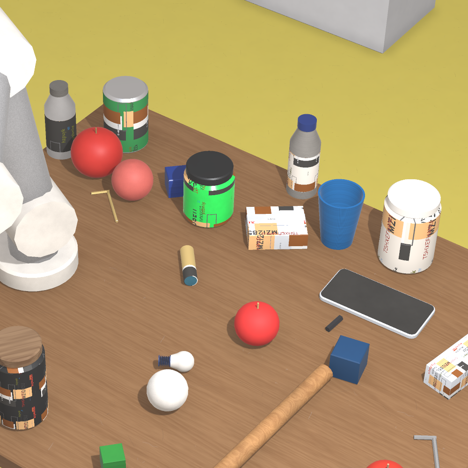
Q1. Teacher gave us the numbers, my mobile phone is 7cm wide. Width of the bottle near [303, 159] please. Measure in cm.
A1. 5cm

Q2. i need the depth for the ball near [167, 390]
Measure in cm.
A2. 197cm

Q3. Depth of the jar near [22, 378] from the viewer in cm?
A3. 190cm

